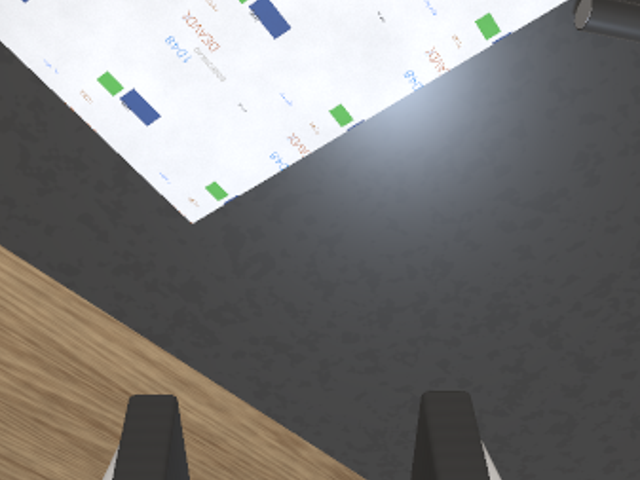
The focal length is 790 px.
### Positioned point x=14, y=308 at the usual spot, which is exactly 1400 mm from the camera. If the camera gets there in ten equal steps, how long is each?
140 mm

